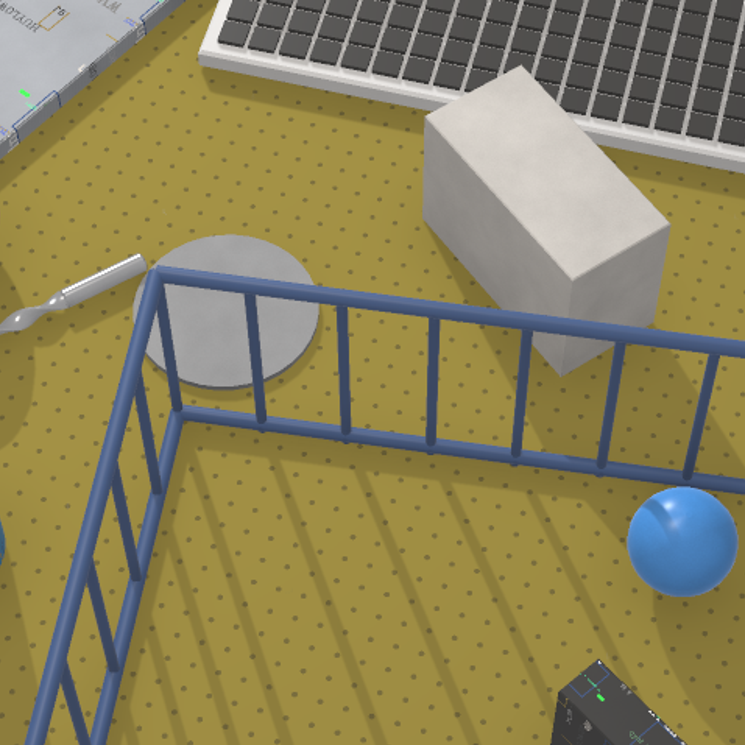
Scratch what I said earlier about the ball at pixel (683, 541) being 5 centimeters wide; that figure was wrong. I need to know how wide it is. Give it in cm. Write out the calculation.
Depth ≈ 111.6 cm
Opposite edges: (644, 503), (722, 581)
Apparent span = √((722 − 644)² + (581 − 503)²) = 110 px
Focal length ≈ 2200 px
Physical span = depth × apparent span ÷ focal length = 111.6 × 110 ÷ 2200 = 5.6 cm
